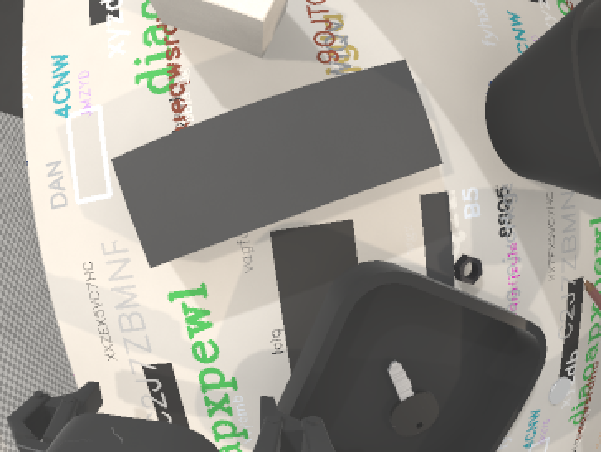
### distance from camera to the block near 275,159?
Approximately 13.5cm.

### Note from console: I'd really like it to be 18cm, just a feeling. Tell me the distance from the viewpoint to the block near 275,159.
Looks like 13.5cm.

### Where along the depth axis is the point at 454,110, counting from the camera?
About 16.8cm from the camera.

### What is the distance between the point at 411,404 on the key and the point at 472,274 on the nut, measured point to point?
About 7.3cm.

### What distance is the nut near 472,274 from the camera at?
I'd estimate 17.4cm.

